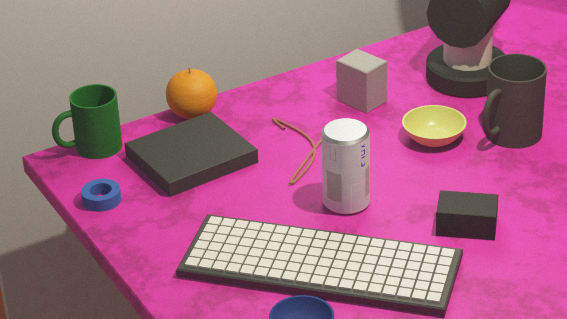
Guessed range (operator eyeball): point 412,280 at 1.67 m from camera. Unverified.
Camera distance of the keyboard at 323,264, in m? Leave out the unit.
1.87
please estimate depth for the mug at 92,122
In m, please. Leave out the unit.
2.1
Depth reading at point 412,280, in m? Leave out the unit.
1.84
